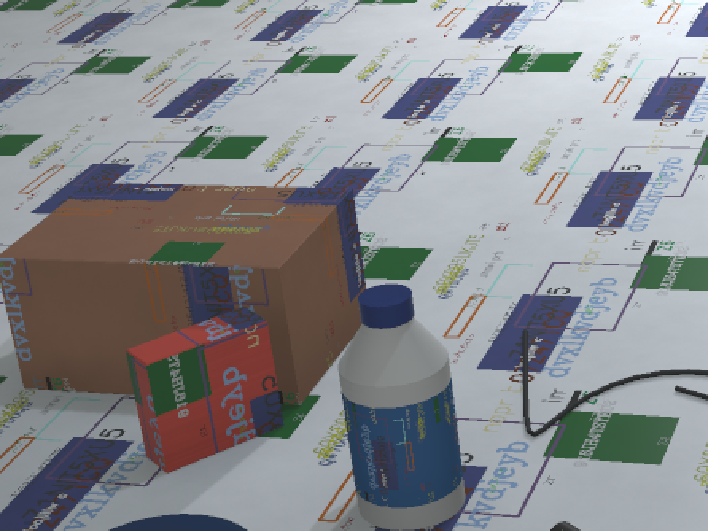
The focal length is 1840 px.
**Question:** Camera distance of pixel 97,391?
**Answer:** Approximately 123.9 centimetres.

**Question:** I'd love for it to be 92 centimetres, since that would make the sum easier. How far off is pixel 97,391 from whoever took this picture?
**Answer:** Approximately 123.9 centimetres.

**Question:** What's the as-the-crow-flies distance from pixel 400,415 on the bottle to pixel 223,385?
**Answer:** Approximately 16.6 centimetres.

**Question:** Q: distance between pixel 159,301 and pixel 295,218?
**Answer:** Approximately 10.6 centimetres.

